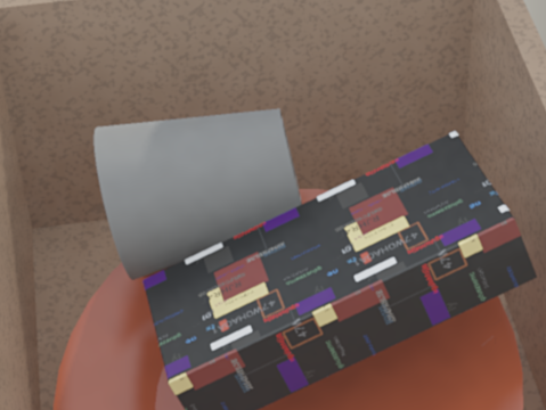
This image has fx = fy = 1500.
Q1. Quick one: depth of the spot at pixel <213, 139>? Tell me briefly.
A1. About 73.4cm.

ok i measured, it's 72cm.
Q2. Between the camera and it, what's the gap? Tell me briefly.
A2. 72cm from the camera.

